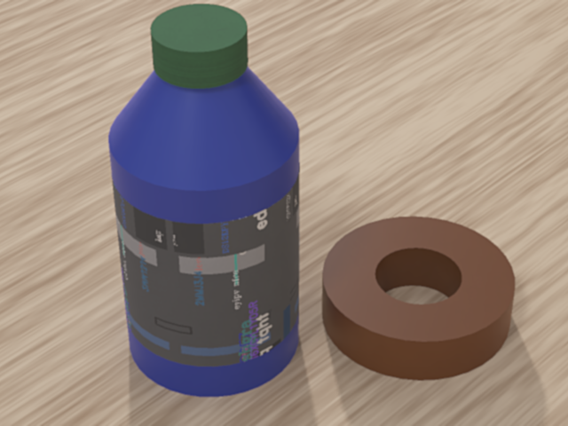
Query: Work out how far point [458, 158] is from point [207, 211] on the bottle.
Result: 0.193 meters.
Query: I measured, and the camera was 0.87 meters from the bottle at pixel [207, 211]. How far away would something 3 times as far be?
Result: 2.61 meters.
